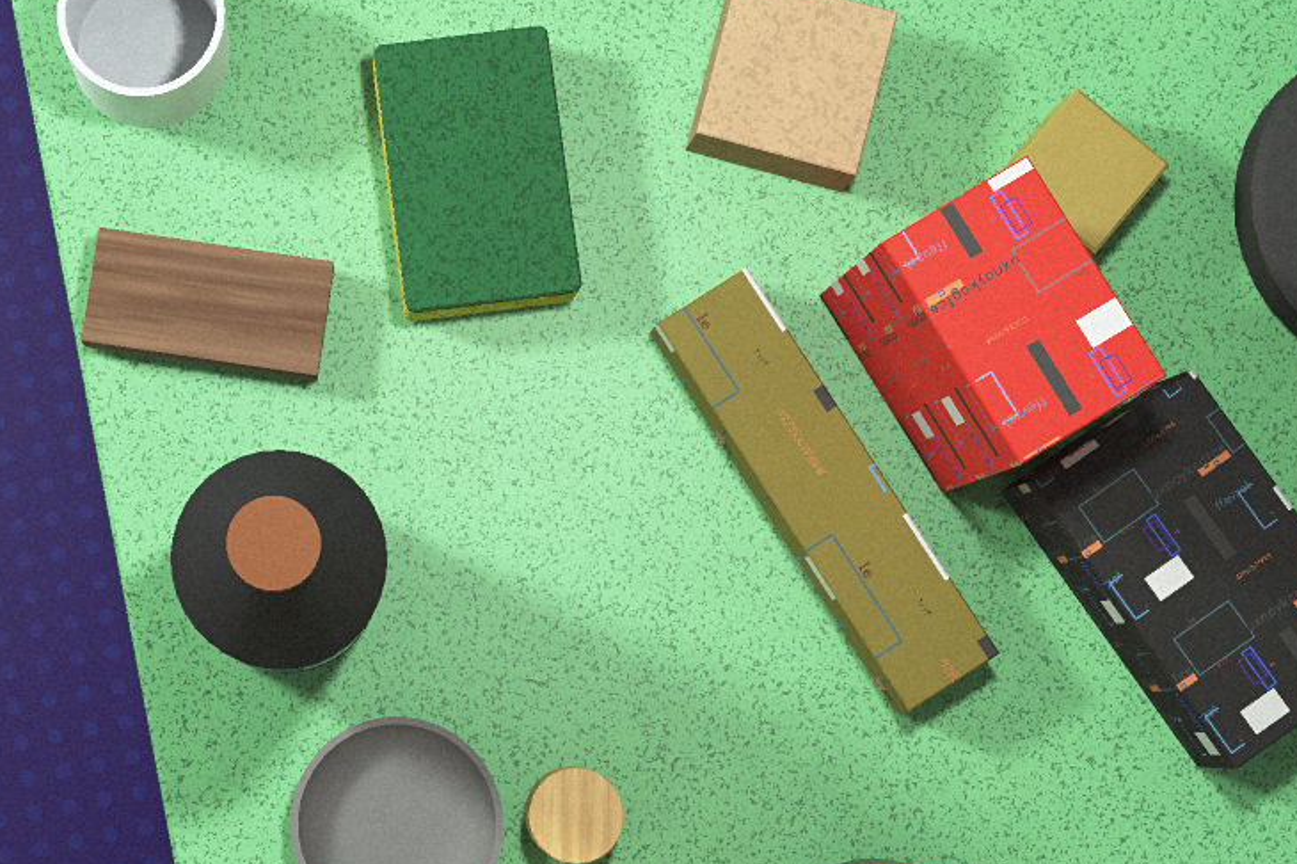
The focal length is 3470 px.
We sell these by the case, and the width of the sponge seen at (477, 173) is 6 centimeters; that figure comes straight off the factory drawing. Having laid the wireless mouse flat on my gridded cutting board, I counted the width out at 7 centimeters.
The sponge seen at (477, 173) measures 6 centimeters across.
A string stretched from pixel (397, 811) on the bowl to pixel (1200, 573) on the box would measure 28 centimeters.
